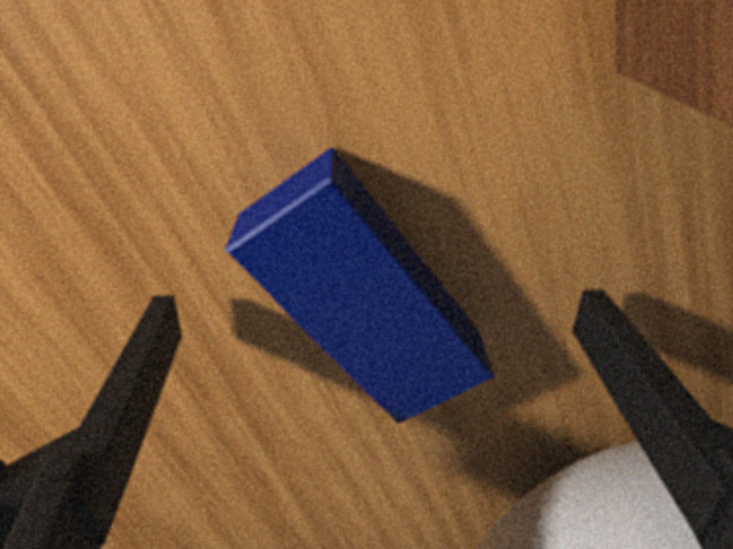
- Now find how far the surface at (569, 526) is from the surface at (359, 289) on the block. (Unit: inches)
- 2.9 inches
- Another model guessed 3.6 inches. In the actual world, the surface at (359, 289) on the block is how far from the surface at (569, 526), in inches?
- 2.9 inches
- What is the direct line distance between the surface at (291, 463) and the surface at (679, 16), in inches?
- 6.3 inches
